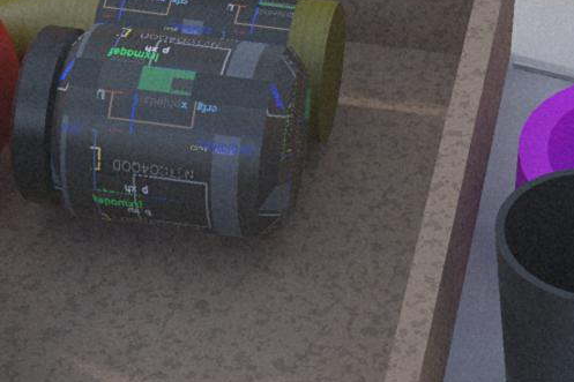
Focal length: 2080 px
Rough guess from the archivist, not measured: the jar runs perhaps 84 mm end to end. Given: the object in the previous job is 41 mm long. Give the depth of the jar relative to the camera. 732 mm
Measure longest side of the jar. 109 mm
